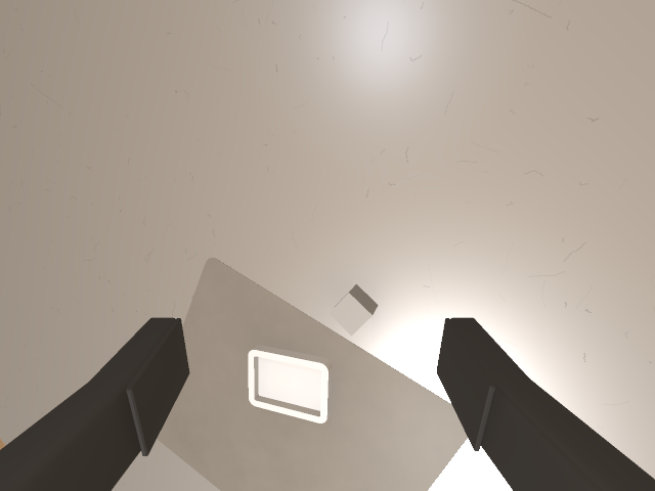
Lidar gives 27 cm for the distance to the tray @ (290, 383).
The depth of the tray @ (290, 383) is 27 cm.
